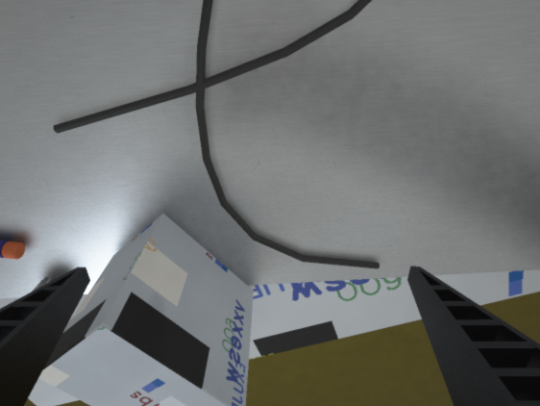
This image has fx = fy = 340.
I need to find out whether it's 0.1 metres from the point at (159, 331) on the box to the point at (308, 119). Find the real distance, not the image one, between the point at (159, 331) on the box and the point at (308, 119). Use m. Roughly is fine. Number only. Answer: 0.14
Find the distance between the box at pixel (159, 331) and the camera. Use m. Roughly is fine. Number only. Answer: 0.17
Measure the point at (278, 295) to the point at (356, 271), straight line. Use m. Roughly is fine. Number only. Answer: 0.06
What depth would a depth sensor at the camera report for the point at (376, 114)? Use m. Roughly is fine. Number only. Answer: 0.2
